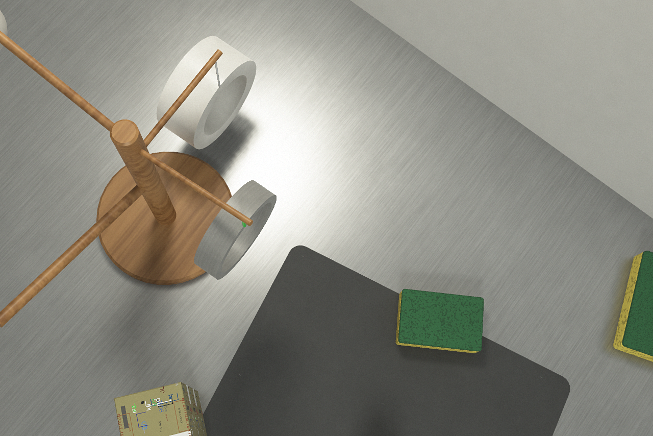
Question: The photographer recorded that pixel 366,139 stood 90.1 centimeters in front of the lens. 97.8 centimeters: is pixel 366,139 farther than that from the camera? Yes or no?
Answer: No.

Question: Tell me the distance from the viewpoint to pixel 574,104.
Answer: Depth: 81.9 centimeters.

